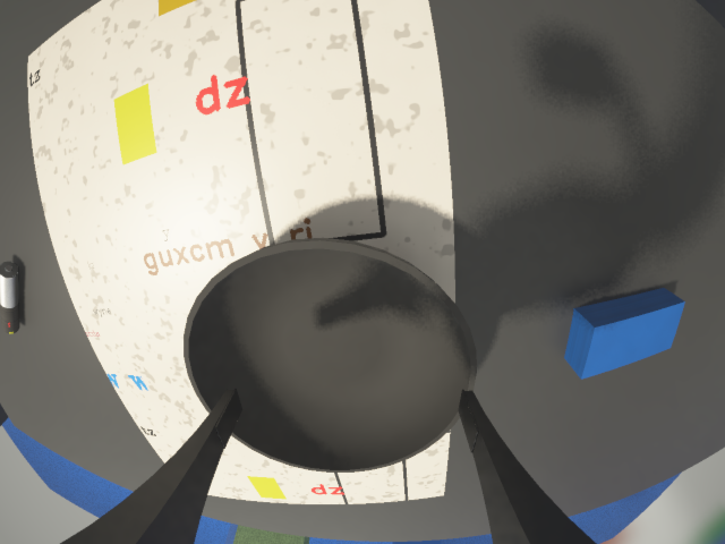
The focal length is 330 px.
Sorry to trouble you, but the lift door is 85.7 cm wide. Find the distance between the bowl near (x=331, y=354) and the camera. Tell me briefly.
In camera coordinates, the bowl near (x=331, y=354) has a depth of 17.5 cm.
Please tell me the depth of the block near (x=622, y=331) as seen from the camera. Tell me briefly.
The block near (x=622, y=331) sits 14.9 cm from the camera.
